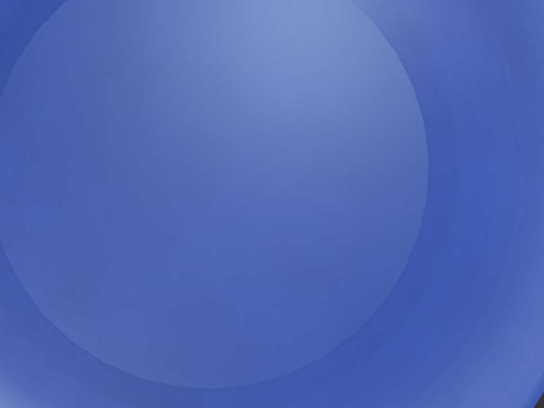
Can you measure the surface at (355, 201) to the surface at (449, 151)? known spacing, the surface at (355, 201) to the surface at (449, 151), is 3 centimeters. 3 centimeters.
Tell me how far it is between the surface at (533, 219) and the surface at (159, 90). 11 centimeters.
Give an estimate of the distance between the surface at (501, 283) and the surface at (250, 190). 7 centimeters.
